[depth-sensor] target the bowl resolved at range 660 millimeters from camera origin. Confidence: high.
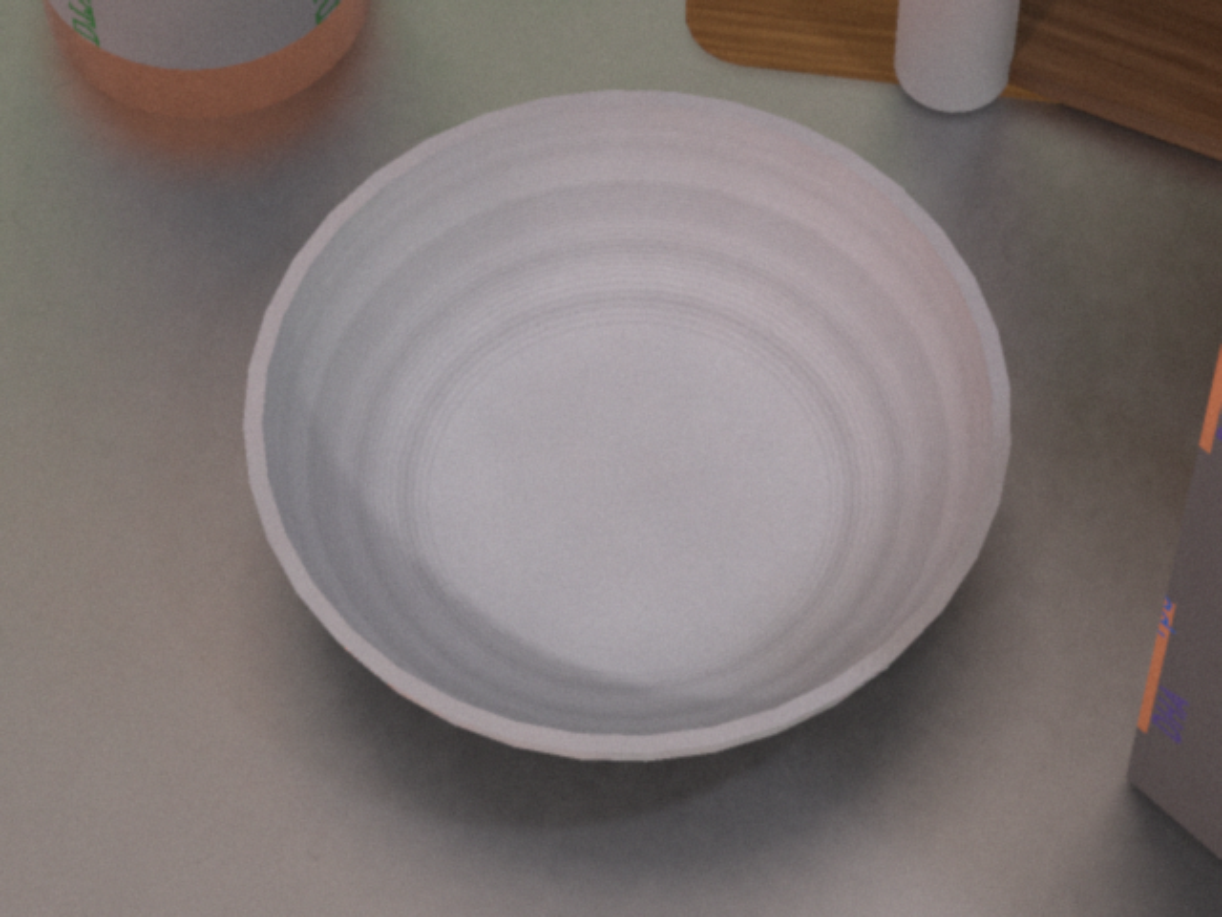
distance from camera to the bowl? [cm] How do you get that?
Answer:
Distance = 66.0 cm (from the question)
There's nothing to calculate: the depth is 66.0 cm.
